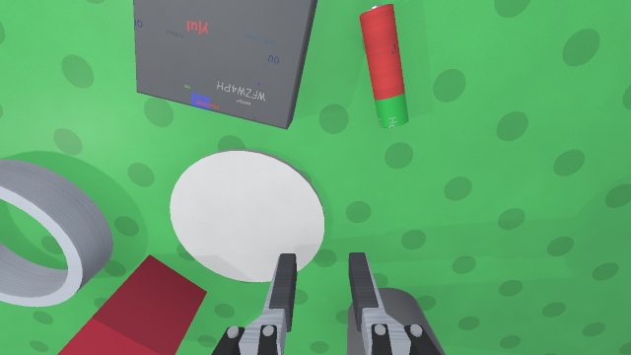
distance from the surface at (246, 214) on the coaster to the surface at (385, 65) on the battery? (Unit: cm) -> roughly 11 centimetres
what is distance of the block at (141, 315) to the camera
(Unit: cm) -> roughly 14.8 centimetres
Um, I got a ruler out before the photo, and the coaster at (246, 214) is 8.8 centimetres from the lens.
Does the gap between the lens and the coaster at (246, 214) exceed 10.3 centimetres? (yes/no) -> no
